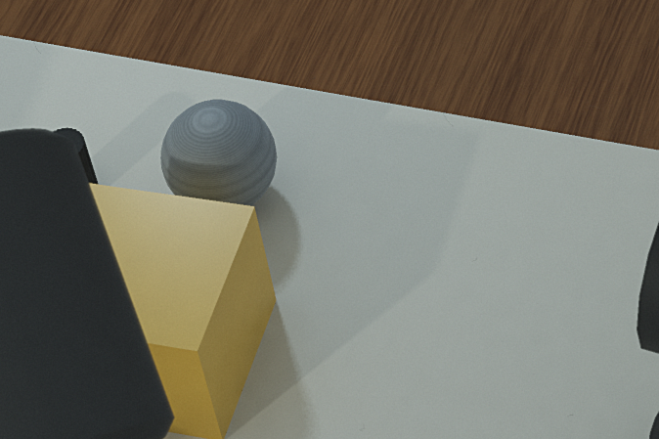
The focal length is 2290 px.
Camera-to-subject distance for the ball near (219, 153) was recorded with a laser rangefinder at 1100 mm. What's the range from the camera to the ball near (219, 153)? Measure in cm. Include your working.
Depth ≈ 110.0 cm (as stated)
No estimate is needed, so the answer is 110.0 cm.
